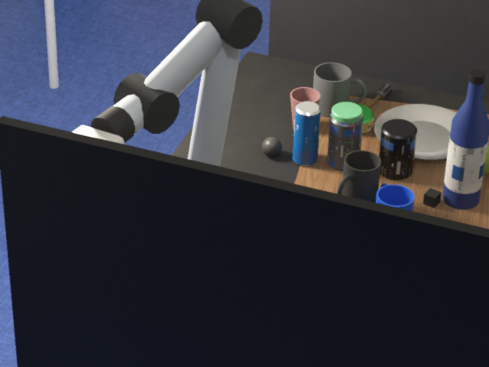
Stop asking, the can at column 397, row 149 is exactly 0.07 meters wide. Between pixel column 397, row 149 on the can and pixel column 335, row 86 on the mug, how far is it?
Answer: 0.26 meters
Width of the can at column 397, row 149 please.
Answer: 0.07 meters
